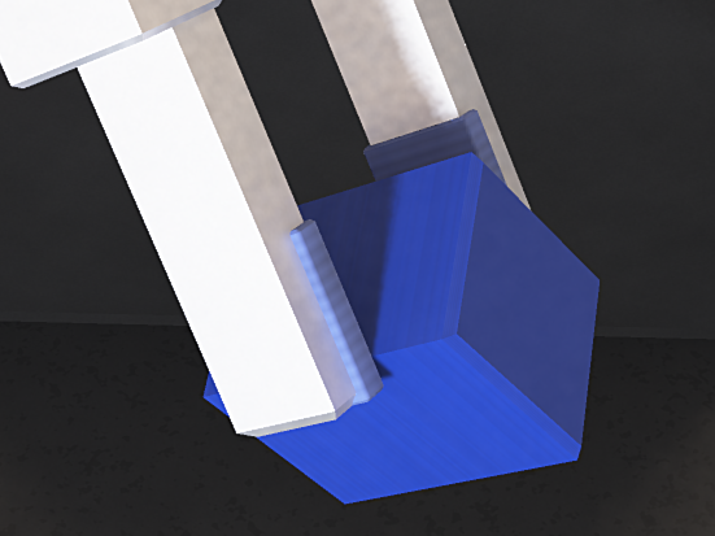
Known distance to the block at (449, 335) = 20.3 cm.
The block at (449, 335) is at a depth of 20.3 cm.
